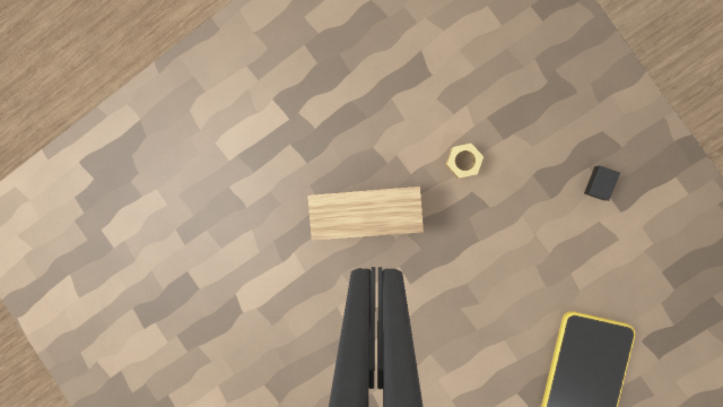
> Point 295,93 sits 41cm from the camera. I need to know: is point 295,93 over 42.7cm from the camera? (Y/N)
N
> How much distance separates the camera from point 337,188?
roughly 40.9cm
